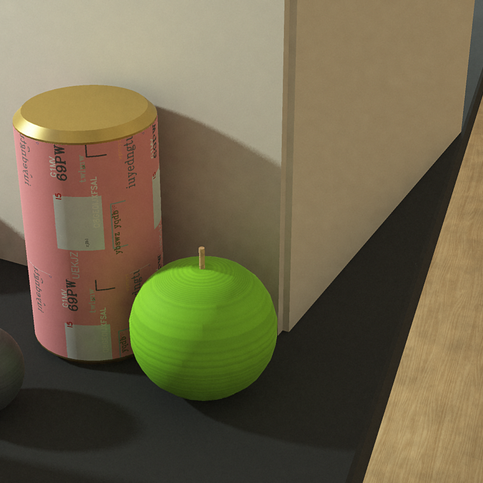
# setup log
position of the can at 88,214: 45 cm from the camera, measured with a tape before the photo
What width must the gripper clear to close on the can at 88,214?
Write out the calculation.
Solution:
Distance from the camera = 45.0 cm (your figure)
Edges: (24, 229), (161, 219)
Apparent span = √((161 - 24)² + (229 - 219)²) = 137 px
Focal length ≈ 1070 px
Actual span = distance from the camera × apparent span / focal length = 45.0 × 137 / 1070 = 5.8 cm
